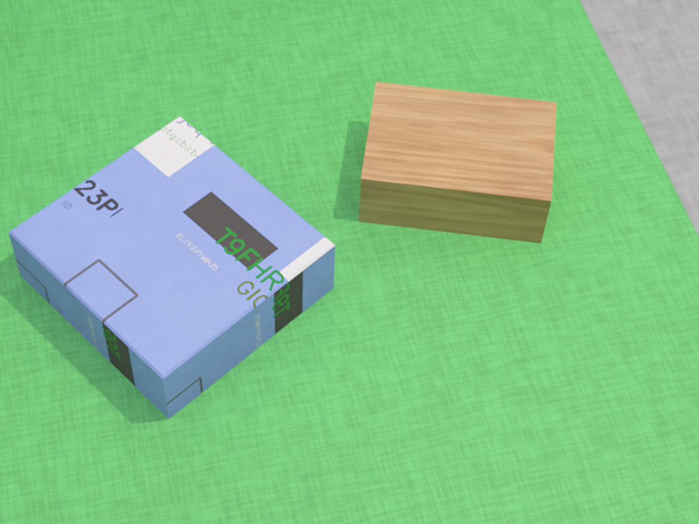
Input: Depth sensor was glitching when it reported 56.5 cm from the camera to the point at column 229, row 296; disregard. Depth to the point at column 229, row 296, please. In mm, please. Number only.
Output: 487
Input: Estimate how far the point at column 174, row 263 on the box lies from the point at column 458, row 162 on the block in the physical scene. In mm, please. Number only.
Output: 117
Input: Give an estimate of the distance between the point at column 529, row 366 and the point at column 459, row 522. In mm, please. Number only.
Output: 69
